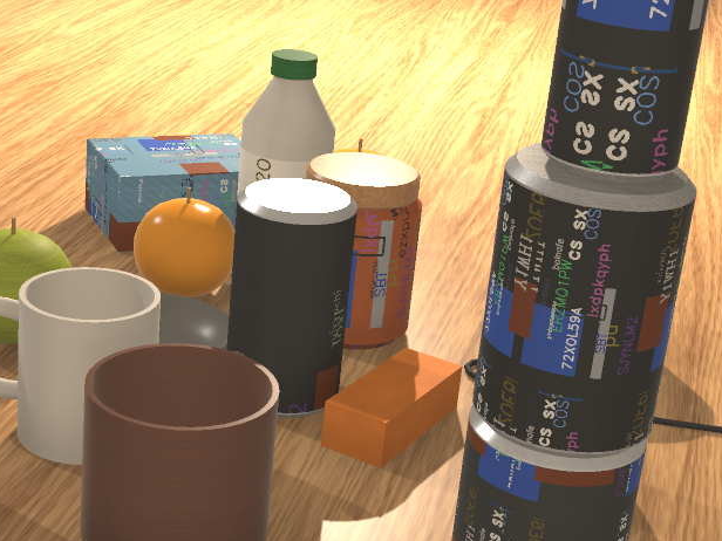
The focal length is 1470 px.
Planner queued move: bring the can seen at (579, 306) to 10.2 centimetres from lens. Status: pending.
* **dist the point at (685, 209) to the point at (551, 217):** 5.1 centimetres
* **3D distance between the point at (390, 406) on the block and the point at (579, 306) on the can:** 25.3 centimetres
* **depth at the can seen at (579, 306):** 55.3 centimetres
